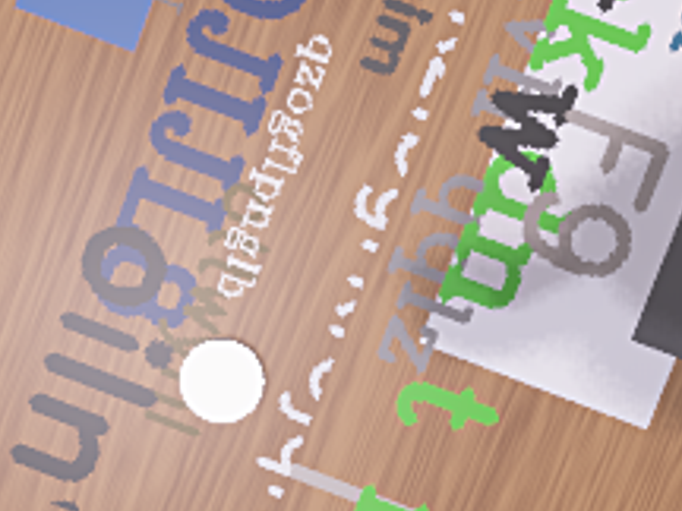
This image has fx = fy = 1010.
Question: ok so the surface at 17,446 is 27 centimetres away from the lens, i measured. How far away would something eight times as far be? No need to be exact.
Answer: 216 centimetres

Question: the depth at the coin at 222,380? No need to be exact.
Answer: 26 centimetres

